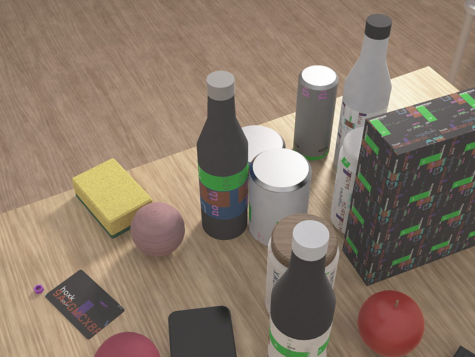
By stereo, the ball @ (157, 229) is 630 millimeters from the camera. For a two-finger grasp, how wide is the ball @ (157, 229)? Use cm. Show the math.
Depth ≈ 63.0 cm, as given
Edge pixels: (130, 229), (184, 229)
Apparent size = 184 - 130 = 54 px
Focal length ≈ 640 px
Physical size = depth * apparent size / focal length = 63.0 * 54 / 640 = 5.3 cm
